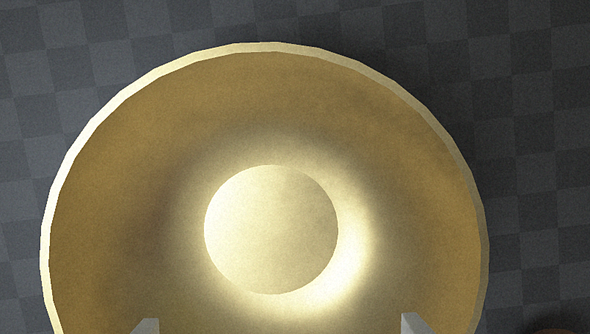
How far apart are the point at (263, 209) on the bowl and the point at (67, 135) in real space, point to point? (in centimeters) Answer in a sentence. The vector from the point at (263, 209) on the bowl to the point at (67, 135) has a length of 9.5 centimetres.
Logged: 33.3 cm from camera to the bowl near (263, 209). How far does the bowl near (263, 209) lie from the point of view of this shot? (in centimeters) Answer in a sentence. The camera is separated from the bowl near (263, 209) by 33.3 centimetres.
